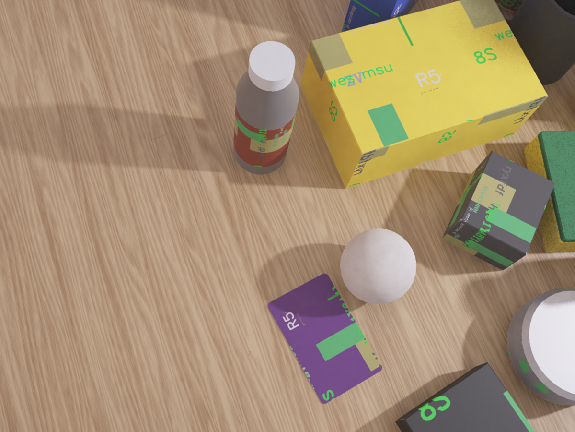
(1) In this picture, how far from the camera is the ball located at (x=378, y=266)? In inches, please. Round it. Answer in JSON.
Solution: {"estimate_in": 19}
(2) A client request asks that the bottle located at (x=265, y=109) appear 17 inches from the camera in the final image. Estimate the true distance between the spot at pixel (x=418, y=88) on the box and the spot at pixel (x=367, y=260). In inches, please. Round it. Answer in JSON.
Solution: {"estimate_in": 6}
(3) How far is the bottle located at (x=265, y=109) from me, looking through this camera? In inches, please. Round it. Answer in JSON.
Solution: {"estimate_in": 18}
